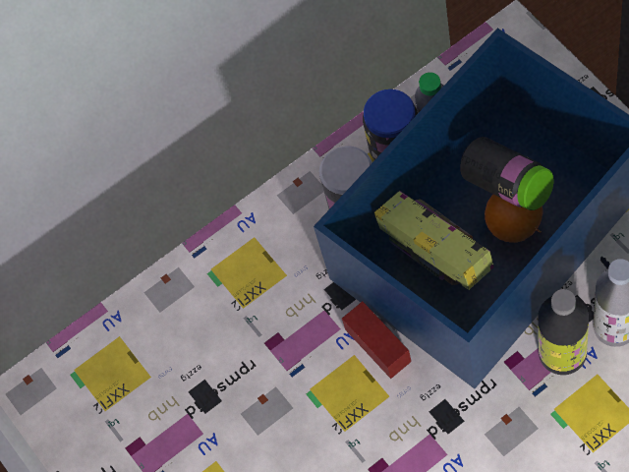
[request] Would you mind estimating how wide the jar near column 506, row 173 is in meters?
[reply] about 0.06 metres
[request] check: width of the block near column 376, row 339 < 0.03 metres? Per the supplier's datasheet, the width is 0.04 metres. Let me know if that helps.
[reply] no
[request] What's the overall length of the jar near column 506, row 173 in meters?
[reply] about 0.12 metres
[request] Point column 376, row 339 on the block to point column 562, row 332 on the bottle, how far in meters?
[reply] about 0.25 metres
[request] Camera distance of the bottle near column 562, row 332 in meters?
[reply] about 1.92 metres
